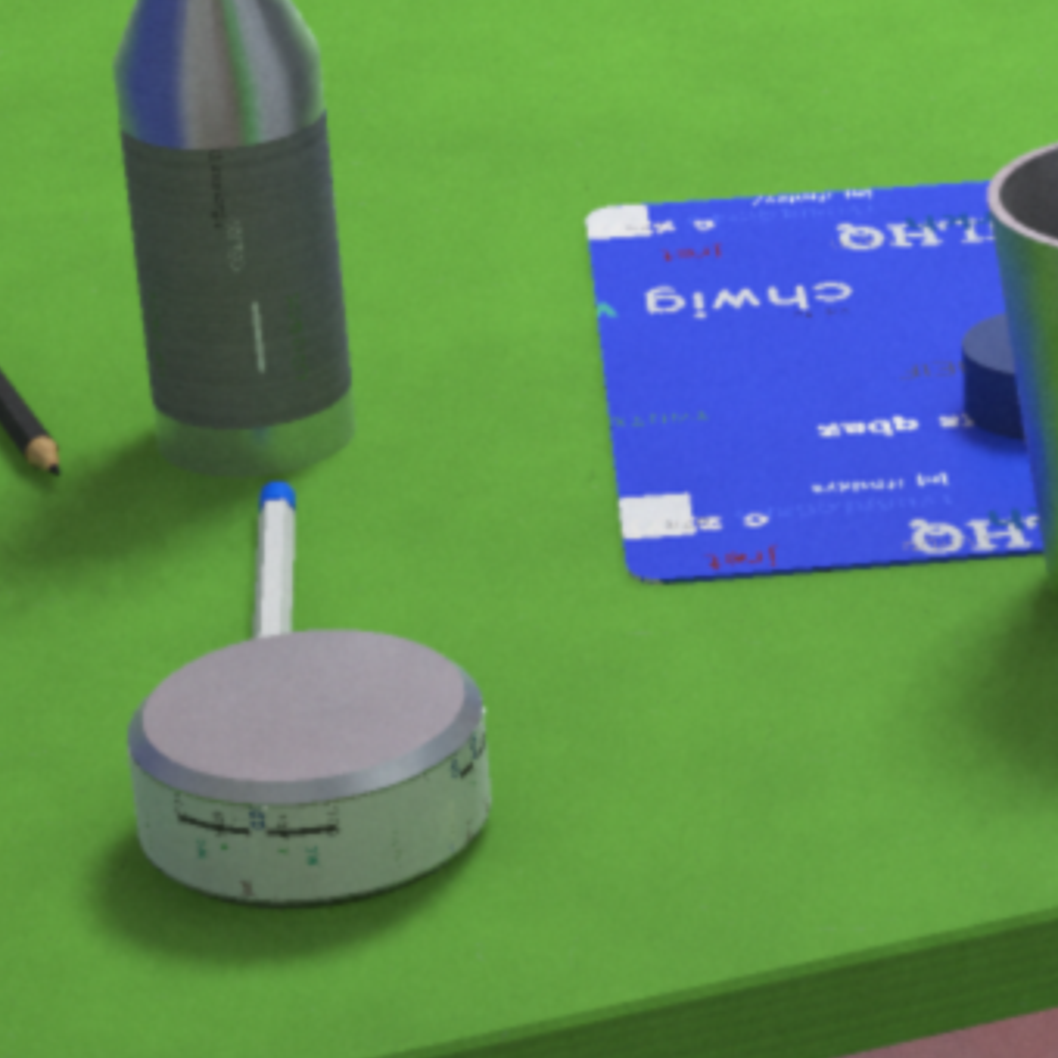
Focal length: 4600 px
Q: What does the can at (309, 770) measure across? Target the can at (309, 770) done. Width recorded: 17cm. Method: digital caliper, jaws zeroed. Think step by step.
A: True size = 17.0 cm (from the question)
Answer: 17.0 cm
